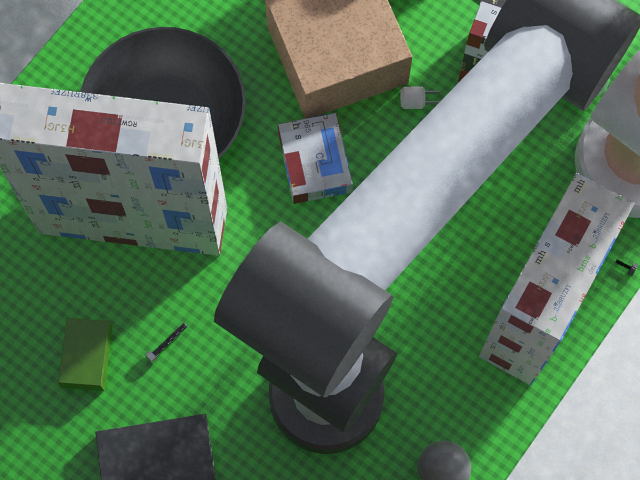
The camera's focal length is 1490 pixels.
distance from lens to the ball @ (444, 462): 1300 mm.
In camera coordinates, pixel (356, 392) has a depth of 1181 mm.
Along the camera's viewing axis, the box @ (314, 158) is 1410 mm out.
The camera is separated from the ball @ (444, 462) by 1300 mm.
